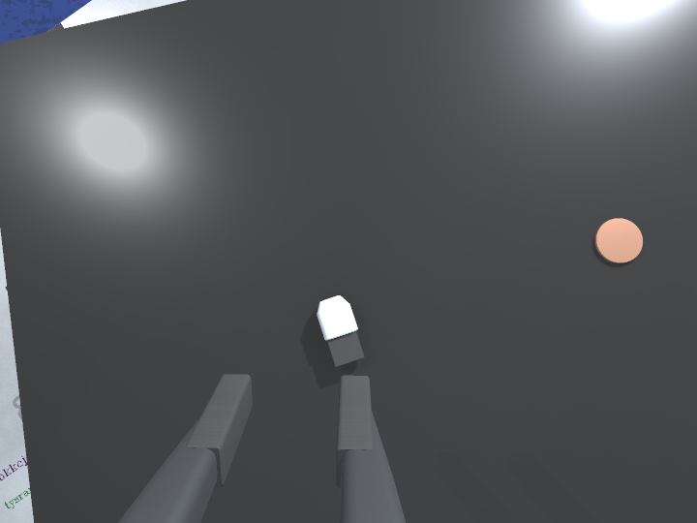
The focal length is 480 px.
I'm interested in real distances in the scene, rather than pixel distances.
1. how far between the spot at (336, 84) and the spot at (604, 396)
0.22 m.
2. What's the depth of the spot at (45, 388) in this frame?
0.27 m.
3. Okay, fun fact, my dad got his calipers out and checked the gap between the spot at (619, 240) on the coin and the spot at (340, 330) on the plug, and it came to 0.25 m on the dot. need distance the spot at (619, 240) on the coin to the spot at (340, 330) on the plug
0.25 m.
